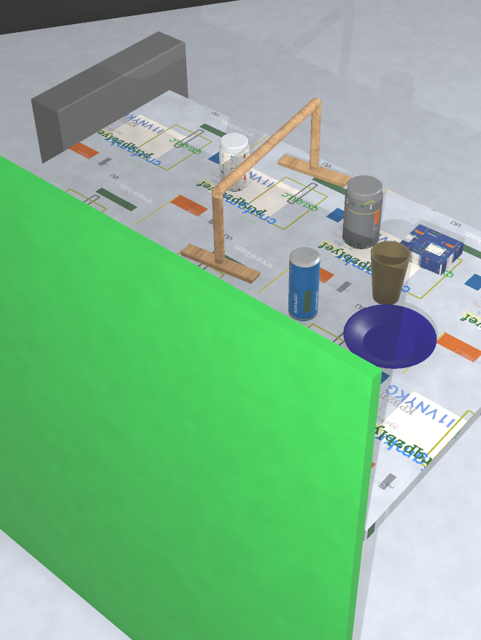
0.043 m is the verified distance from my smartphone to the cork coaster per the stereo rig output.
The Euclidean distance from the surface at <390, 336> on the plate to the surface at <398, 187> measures 1.9 m.
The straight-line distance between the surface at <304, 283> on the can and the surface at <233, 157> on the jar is 0.4 m.
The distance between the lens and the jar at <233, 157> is 2.1 m.
